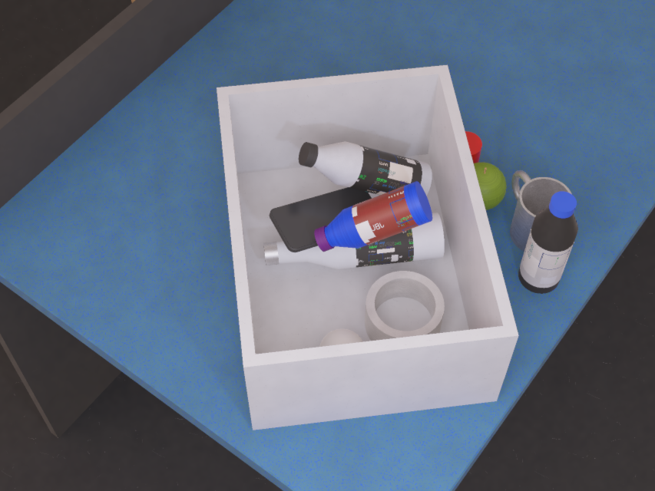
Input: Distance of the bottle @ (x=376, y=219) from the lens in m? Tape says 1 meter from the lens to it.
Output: 1 meter.
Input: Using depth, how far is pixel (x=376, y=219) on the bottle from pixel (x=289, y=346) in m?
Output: 0.17 meters.
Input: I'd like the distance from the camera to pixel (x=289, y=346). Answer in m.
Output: 1.06 meters.
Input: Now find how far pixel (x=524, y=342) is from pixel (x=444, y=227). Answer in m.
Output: 0.16 meters.
